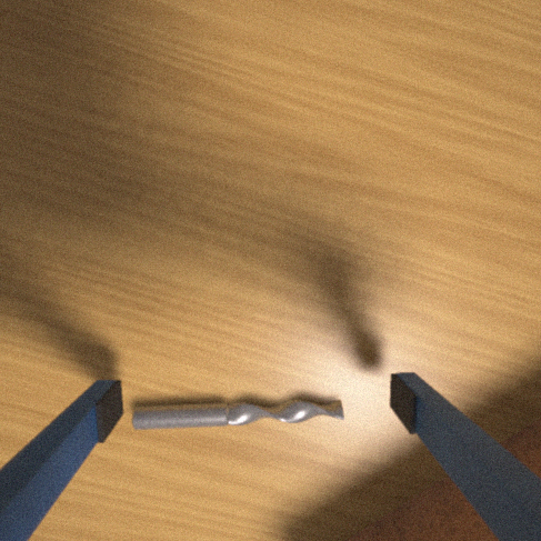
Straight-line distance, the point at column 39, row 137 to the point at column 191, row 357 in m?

0.08

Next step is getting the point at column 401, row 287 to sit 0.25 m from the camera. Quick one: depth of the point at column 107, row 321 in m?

0.13

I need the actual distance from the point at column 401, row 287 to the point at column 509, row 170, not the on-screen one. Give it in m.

0.05

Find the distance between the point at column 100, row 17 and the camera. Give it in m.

0.12

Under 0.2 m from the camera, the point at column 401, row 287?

yes

